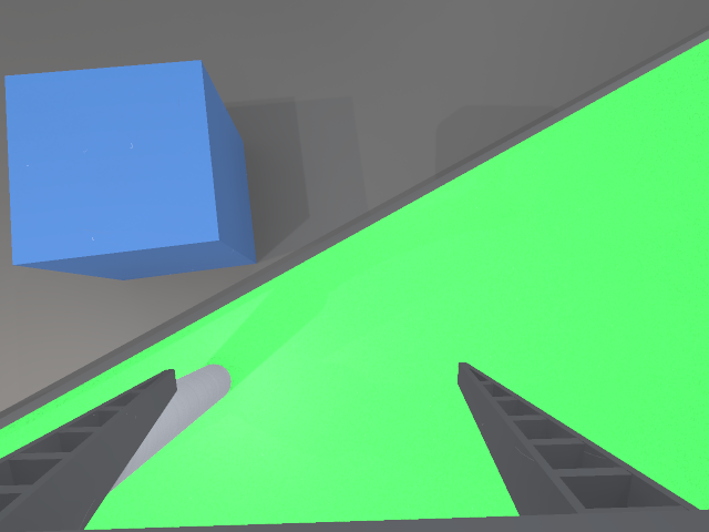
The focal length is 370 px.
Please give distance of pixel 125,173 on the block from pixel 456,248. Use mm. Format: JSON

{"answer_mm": 973}

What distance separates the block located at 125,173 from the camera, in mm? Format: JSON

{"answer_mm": 101}

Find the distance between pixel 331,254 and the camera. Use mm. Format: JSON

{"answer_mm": 988}

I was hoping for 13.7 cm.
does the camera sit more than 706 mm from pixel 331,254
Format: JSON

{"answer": true}

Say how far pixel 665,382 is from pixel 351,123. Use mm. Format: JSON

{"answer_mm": 1253}

